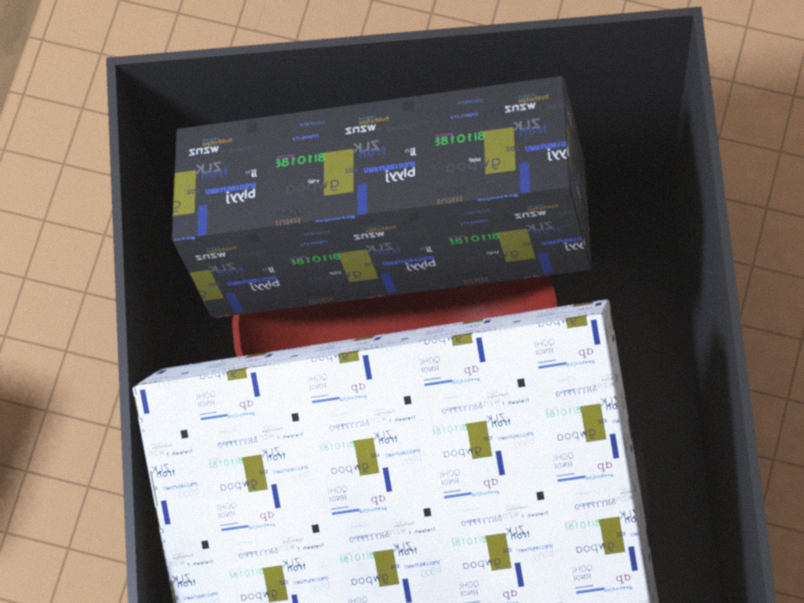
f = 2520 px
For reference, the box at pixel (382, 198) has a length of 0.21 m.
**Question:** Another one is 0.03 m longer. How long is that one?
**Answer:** 0.24 m.

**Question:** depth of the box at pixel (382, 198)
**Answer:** 1.24 m.

